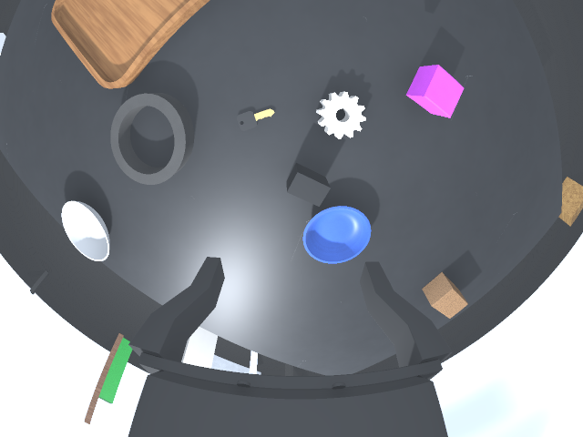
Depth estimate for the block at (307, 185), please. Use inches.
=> About 8.6 in.
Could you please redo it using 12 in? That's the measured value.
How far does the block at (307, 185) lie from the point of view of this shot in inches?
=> 12 in.
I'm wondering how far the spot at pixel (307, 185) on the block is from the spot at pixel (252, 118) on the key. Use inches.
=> About 4.8 in.
